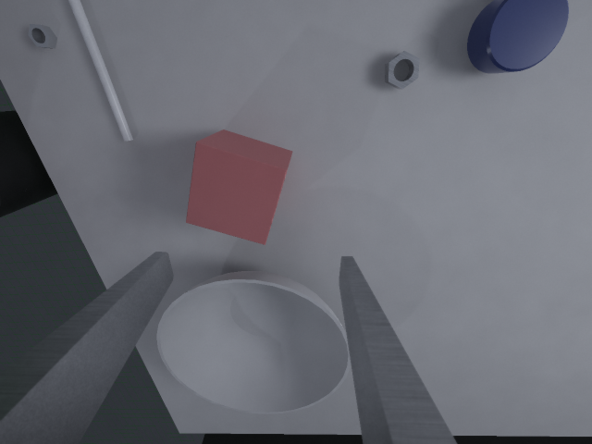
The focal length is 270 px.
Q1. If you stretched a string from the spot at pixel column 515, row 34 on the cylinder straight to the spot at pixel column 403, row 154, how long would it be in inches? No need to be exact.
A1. 3

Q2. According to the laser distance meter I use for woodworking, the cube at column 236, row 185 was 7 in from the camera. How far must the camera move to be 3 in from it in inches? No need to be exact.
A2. 4

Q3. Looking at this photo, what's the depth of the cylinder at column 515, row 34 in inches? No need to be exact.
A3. 6

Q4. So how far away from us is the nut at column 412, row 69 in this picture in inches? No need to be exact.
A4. 7

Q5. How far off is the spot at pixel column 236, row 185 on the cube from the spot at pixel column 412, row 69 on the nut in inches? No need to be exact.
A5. 6

